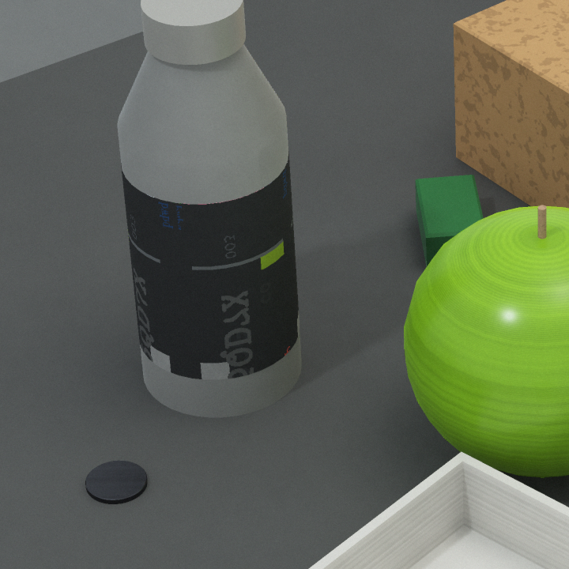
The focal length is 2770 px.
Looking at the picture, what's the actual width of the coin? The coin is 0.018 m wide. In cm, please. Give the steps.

Actual span = 1.8 cm (your figure)
So the width is 1.8 cm.
